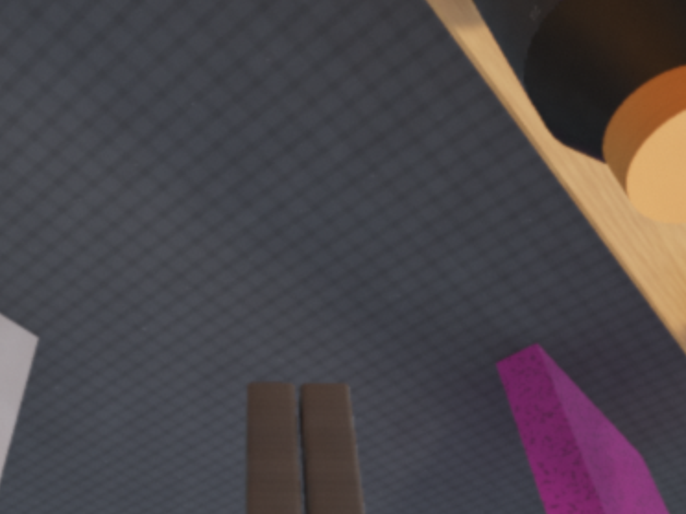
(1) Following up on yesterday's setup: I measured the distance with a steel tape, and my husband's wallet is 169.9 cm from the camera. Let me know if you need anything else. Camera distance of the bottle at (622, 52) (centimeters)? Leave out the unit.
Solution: 16.5
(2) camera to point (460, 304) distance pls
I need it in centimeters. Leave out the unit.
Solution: 159.8
